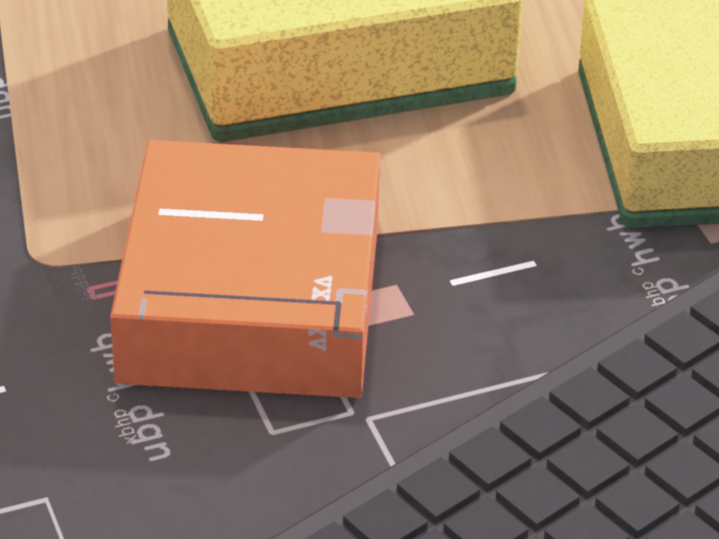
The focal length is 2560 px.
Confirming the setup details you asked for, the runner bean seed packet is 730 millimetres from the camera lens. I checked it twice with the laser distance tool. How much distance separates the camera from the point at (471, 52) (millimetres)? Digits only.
834

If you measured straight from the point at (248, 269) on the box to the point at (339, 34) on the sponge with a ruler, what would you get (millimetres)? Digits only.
108

